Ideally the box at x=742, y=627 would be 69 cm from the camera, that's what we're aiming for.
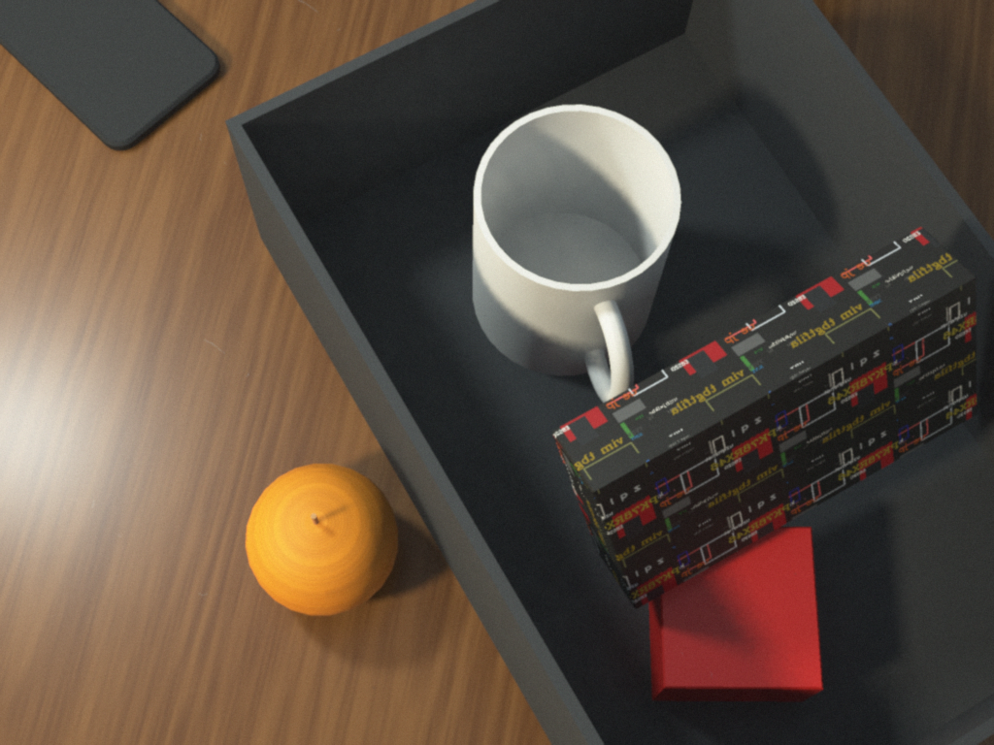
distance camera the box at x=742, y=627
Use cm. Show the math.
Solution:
True size ≈ 7.5 cm
Endpoints: (649, 618), (818, 613)
Size in the image = sqrt((818 - 649)^2 + (618 - 613)^2) = 169 px
Focal length ≈ 1480 px
Distance = focal length * true size / size in the image = 1480 * 7.5 / 169 = 65.7 cm
